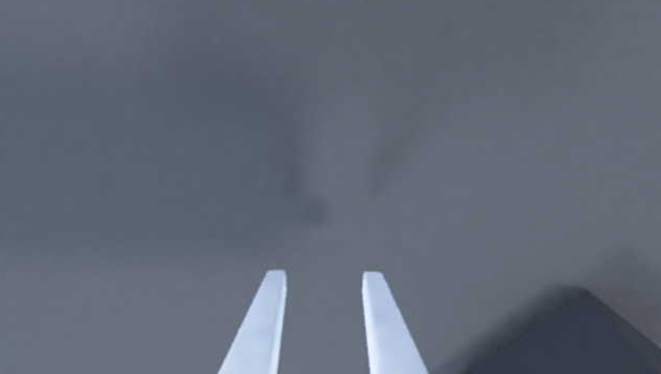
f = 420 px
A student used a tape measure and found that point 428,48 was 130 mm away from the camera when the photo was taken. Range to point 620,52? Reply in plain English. The distance between the lens and point 620,52 is 133 mm.
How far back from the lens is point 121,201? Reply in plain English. The depth of point 121,201 is 151 mm.
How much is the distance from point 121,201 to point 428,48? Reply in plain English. The straight-line distance between point 121,201 and point 428,48 is 118 mm.
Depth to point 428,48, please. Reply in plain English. The depth of point 428,48 is 130 mm.
